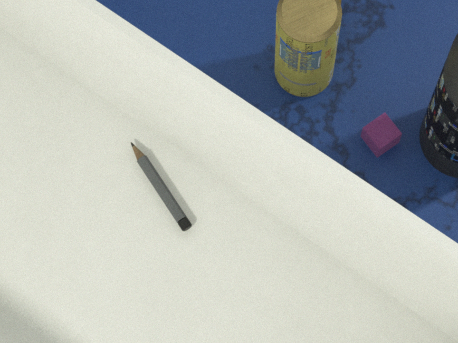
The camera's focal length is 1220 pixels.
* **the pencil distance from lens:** 106.3 centimeters.
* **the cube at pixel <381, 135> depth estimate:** 106.7 centimeters.
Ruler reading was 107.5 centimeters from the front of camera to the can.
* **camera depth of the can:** 107.5 centimeters.
